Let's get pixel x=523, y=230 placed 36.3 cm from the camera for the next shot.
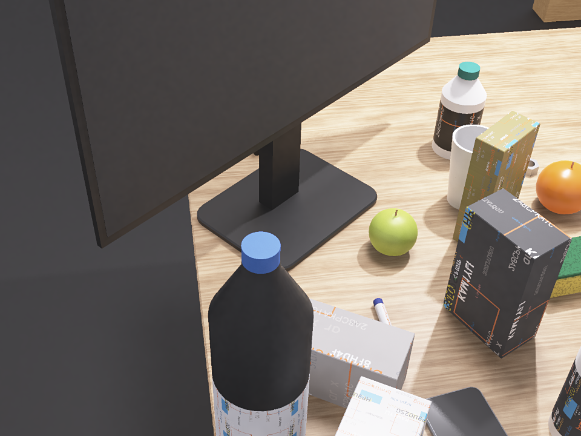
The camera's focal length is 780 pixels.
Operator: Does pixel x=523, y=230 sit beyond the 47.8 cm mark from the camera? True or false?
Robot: True
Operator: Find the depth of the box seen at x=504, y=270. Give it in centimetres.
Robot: About 84.2 cm
